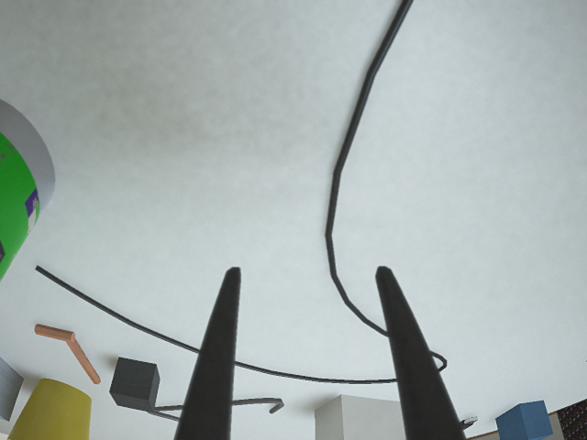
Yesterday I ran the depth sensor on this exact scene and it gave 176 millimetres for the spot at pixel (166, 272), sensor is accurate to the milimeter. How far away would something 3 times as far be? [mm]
528 millimetres
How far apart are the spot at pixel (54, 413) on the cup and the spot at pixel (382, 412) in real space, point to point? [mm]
298 millimetres
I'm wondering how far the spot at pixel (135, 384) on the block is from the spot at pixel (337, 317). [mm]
152 millimetres
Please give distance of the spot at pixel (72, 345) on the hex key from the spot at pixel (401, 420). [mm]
272 millimetres
